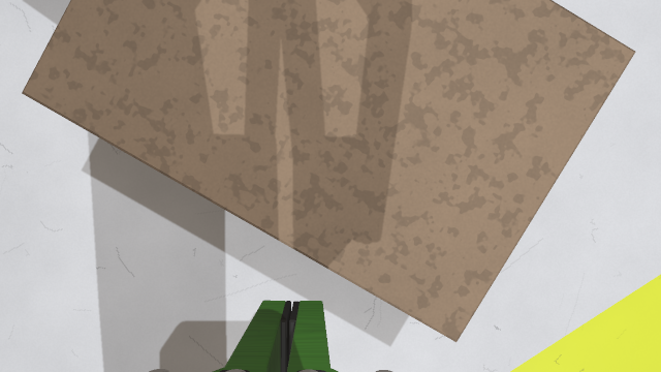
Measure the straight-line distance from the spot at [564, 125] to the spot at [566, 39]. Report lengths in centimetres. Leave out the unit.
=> 2.3
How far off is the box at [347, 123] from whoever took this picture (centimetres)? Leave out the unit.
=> 12.6
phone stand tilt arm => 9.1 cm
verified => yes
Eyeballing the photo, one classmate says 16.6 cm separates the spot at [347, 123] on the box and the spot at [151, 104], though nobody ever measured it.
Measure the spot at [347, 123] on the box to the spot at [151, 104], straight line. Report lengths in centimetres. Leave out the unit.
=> 5.4
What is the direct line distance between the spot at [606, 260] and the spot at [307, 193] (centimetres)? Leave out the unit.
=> 14.5
